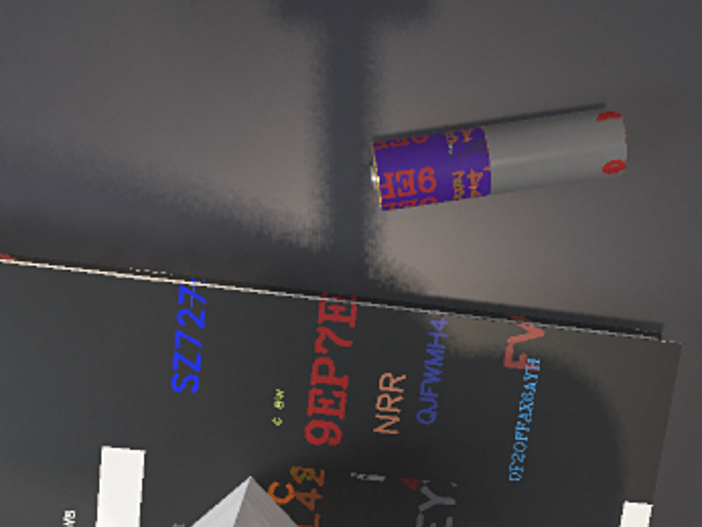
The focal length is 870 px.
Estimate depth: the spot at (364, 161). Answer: approx. 0.244 meters
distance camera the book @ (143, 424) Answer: approx. 0.235 meters
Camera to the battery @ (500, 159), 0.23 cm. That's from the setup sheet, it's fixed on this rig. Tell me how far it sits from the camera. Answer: 0.23 cm can't be right. It looks like about 0.225 meters.
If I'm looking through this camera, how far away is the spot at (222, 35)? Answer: approx. 0.24 meters
